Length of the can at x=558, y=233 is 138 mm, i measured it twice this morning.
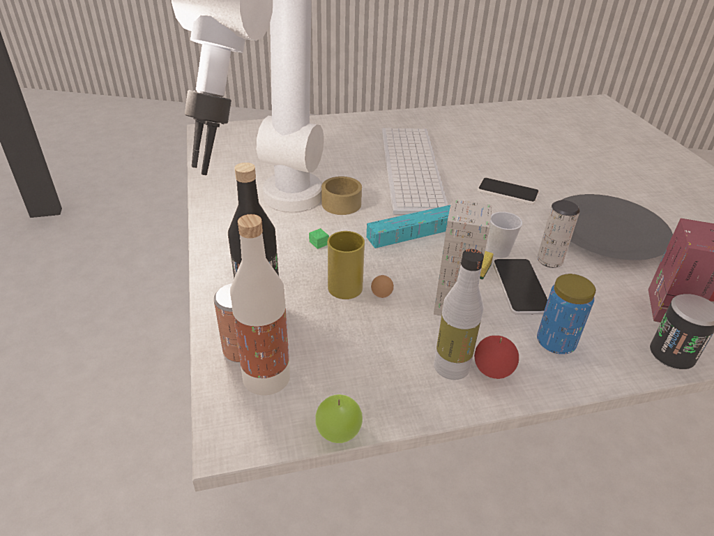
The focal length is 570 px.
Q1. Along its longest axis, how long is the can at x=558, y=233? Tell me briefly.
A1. 138 mm.

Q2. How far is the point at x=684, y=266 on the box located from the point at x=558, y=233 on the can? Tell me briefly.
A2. 226 mm

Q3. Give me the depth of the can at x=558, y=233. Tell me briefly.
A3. 1104 mm.

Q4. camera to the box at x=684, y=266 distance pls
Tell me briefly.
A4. The depth is 960 mm.

